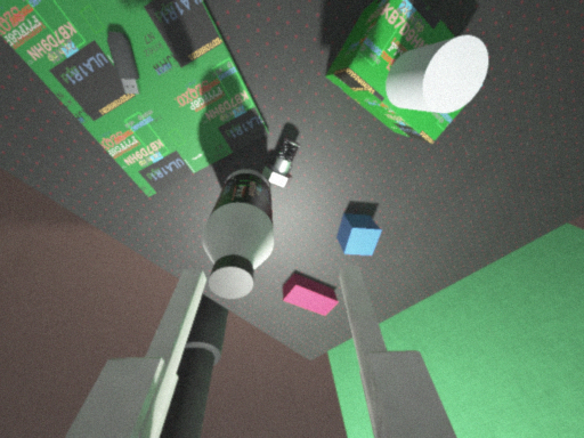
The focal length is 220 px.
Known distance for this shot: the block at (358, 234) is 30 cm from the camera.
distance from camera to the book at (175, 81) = 22.2 cm
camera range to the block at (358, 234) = 30 cm
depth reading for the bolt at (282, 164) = 25.8 cm
